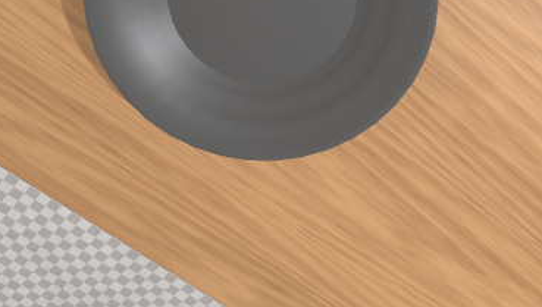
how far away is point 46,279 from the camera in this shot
165.1 centimetres
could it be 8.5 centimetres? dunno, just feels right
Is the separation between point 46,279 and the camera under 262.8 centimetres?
yes
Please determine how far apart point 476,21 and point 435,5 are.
3.3 centimetres
